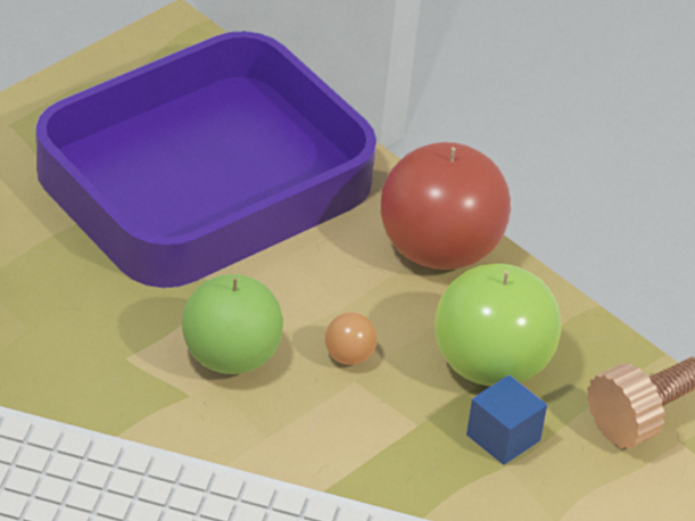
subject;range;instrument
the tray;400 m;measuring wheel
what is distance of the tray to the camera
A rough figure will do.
About 1.7 m, going by the photo. Is 400 m a typo?
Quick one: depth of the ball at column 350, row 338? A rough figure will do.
1.6 m, roughly.
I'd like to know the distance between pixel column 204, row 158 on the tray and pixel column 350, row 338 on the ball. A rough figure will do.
About 0.2 m, straight-line.
